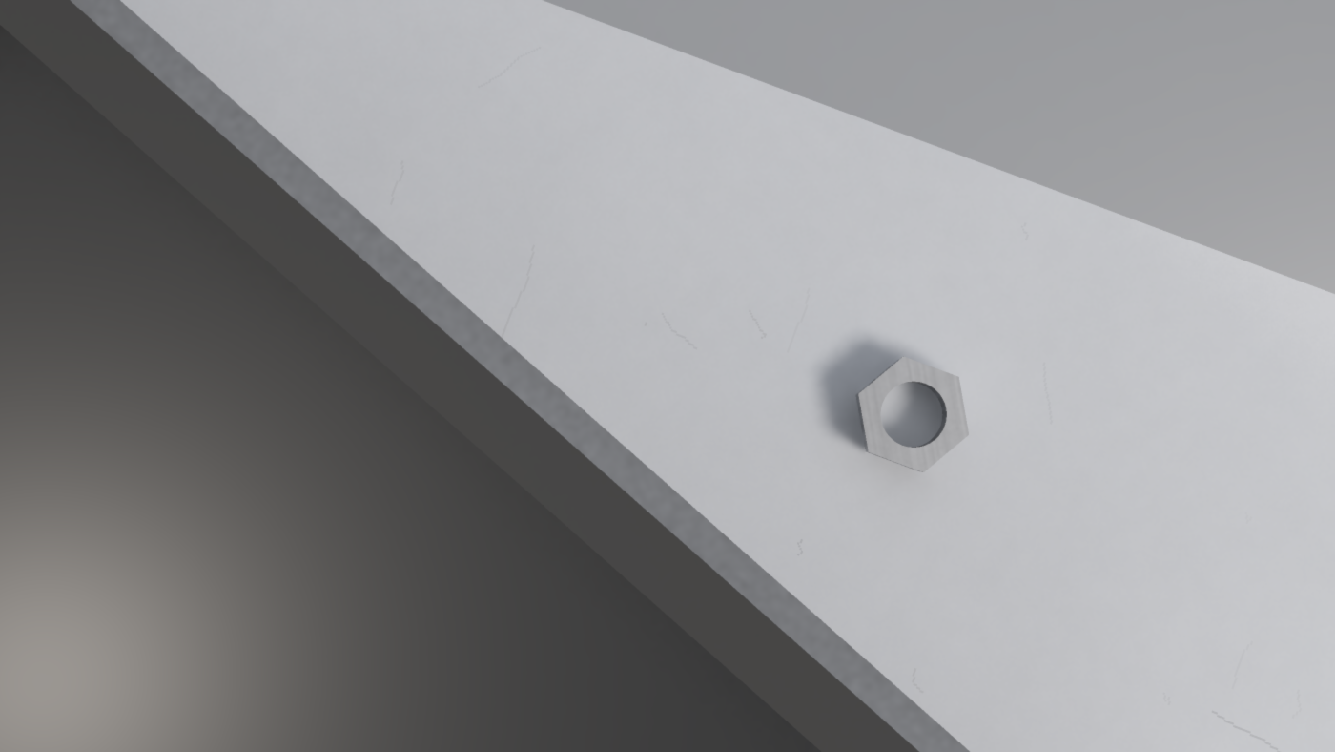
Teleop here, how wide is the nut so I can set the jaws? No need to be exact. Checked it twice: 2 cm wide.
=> 2 cm
